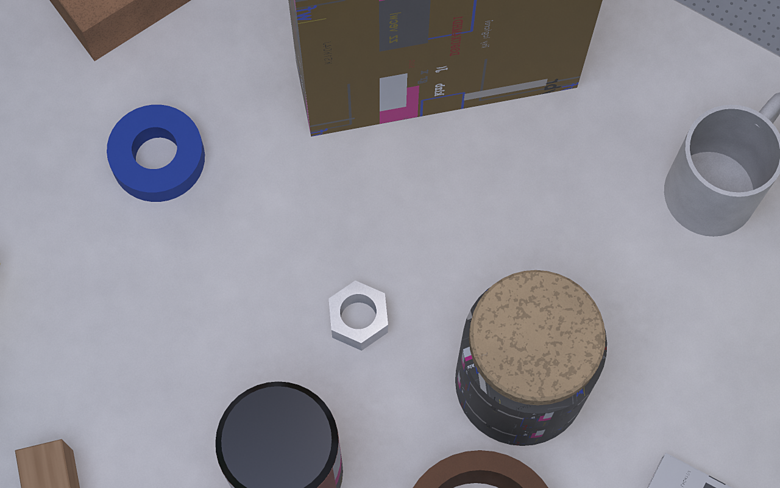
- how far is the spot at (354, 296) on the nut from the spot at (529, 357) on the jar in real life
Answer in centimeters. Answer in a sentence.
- The straight-line distance between the spot at (529, 357) on the jar and the spot at (354, 296) on the nut is 17 centimeters.
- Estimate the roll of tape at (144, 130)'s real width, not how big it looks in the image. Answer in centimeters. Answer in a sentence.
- The span of the roll of tape at (144, 130) from edge to edge is 6.6 centimeters.
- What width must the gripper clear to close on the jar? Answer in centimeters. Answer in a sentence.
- The jar measures 8.7 centimeters across.
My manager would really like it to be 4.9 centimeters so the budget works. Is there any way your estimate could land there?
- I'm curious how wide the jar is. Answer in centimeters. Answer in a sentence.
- The width of the jar is 8.7 centimeters.
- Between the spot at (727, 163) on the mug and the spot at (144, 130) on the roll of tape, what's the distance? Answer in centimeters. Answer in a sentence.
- The spot at (727, 163) on the mug and the spot at (144, 130) on the roll of tape are 41.5 centimeters apart.
